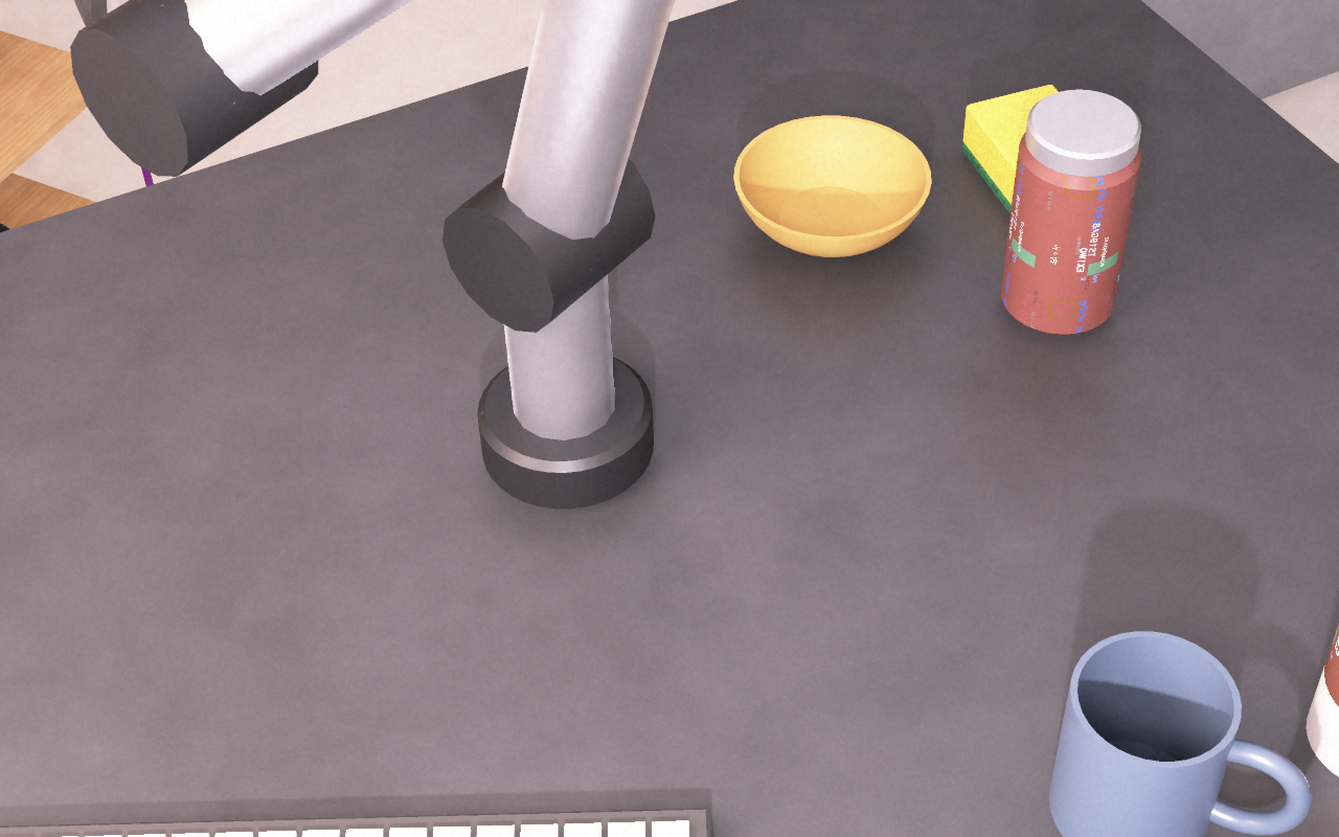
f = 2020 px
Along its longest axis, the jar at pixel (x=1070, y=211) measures 134 mm.
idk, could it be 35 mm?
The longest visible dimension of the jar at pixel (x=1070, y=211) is 134 mm.
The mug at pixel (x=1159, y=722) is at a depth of 901 mm.
